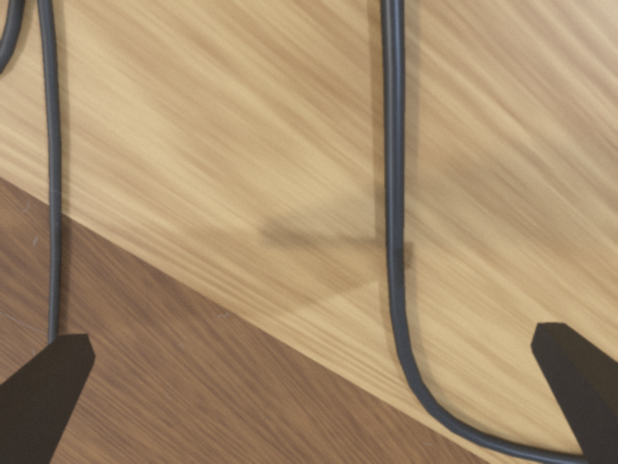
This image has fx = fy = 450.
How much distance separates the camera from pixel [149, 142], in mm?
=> Roughly 126 mm
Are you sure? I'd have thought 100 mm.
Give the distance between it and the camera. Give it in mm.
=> Roughly 126 mm
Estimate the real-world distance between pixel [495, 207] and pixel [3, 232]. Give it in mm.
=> Roughly 153 mm
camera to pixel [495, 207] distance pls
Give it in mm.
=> Roughly 132 mm
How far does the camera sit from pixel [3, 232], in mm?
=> Roughly 143 mm
